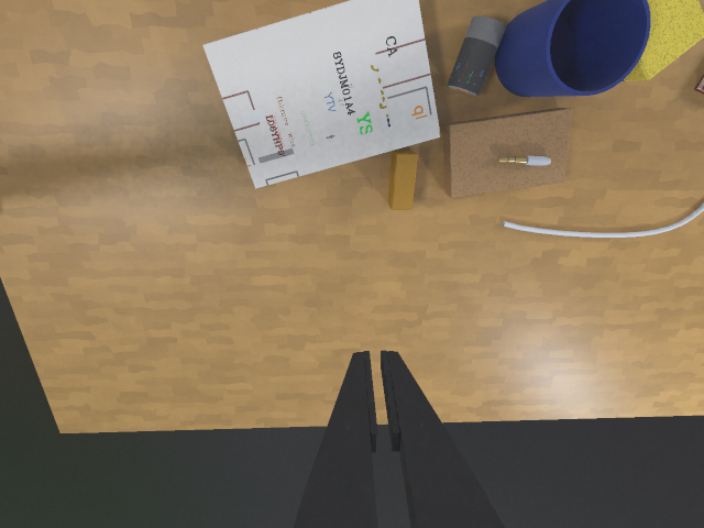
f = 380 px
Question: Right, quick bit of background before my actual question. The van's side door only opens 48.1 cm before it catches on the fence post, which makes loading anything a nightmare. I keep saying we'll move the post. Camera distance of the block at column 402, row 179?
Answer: 39.6 cm

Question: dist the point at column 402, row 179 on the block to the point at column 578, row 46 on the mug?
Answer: 21.1 cm

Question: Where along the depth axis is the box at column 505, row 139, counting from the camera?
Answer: 39.1 cm

